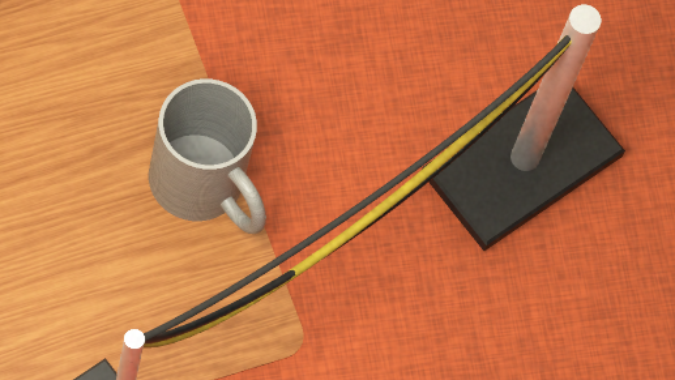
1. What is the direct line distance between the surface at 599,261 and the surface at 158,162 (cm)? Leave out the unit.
32
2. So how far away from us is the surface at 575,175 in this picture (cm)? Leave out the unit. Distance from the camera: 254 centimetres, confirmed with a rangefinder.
254
